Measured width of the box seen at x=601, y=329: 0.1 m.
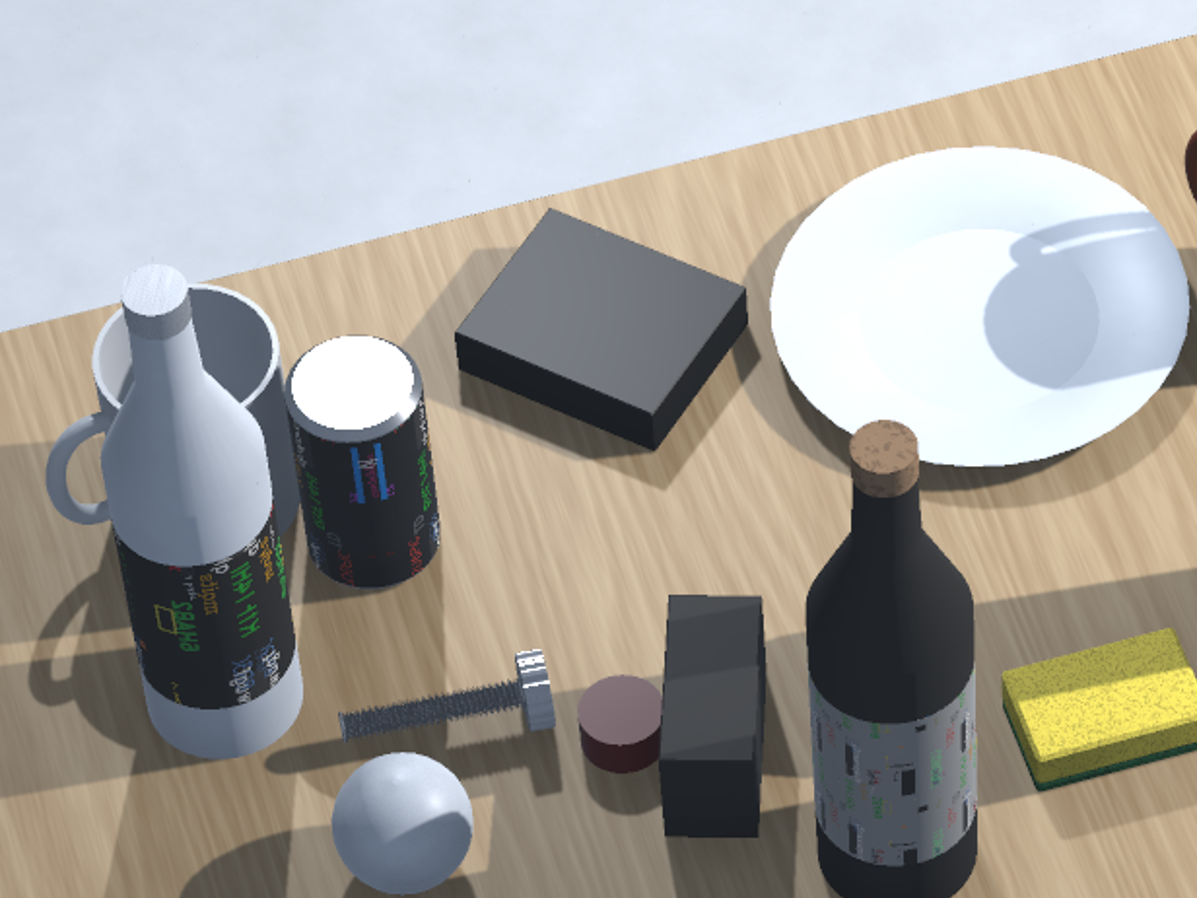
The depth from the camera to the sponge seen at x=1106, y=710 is 2.49 m.
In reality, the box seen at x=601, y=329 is 0.1 m wide.
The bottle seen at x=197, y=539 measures 0.06 m across.
